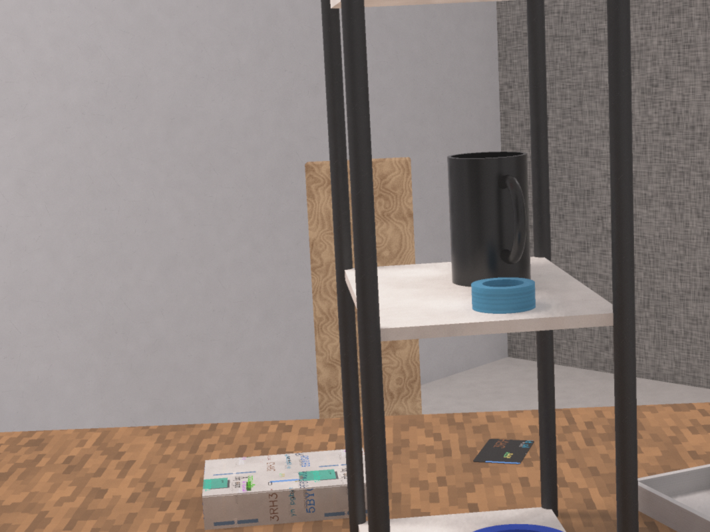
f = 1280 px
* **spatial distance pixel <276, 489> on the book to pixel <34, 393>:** 282.1 cm.
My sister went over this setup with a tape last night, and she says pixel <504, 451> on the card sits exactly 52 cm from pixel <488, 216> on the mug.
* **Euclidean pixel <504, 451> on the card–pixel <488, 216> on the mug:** 52 cm.
